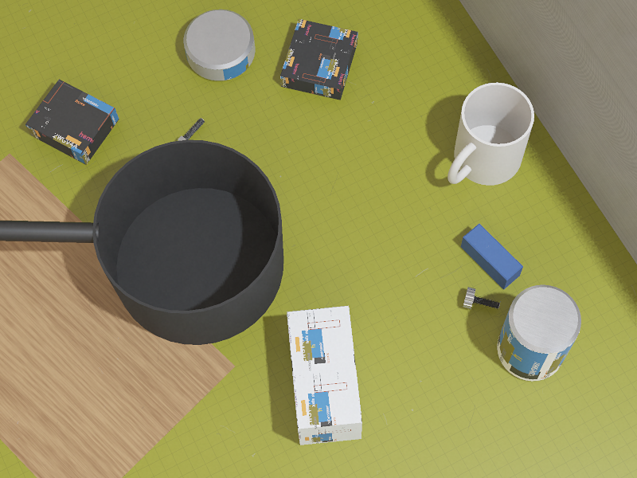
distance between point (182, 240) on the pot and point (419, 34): 39 cm.
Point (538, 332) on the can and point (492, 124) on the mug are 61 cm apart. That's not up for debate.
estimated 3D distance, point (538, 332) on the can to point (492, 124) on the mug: 61 cm.
